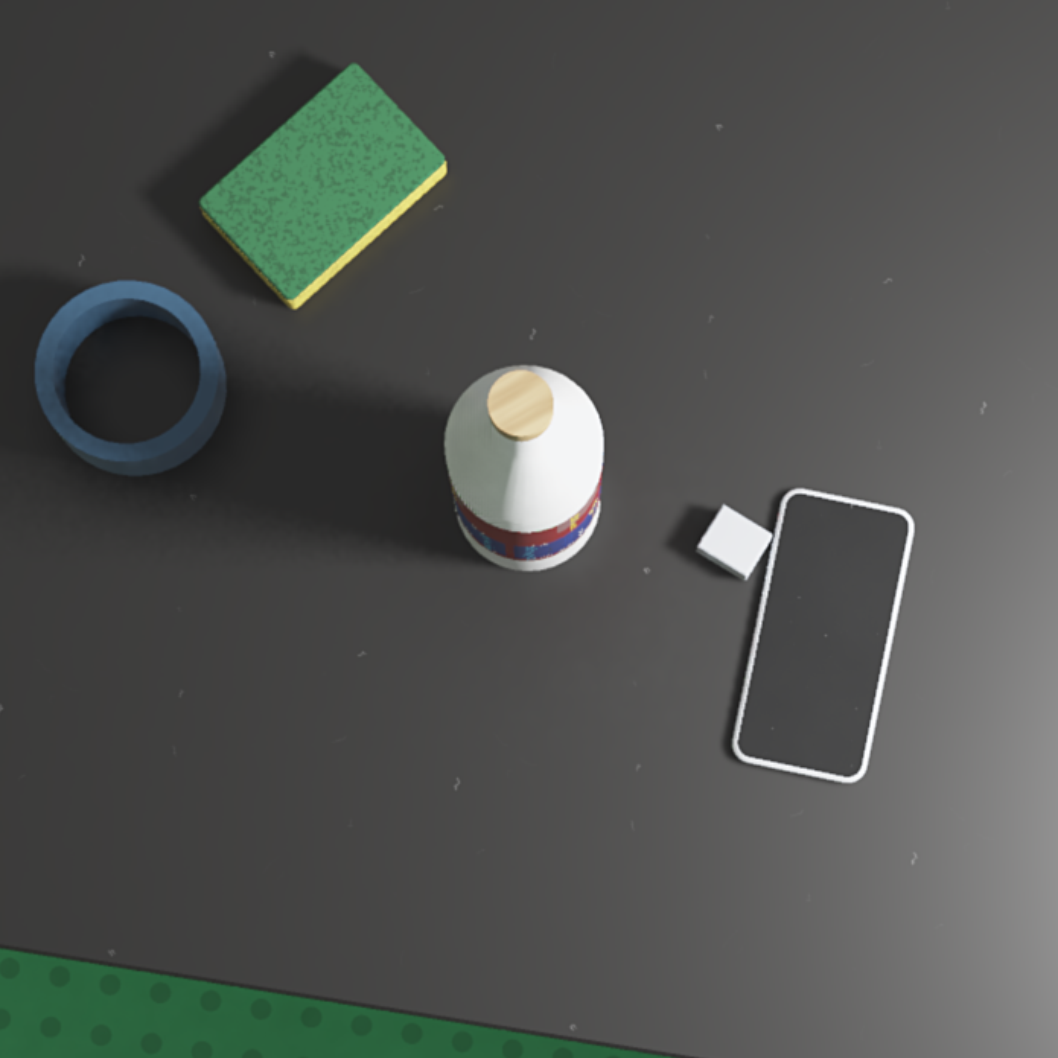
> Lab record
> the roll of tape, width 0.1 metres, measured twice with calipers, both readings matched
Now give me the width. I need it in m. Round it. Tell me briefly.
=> 0.1 metres
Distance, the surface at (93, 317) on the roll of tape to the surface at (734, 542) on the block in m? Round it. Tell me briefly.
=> Straight line: 0.4 metres.
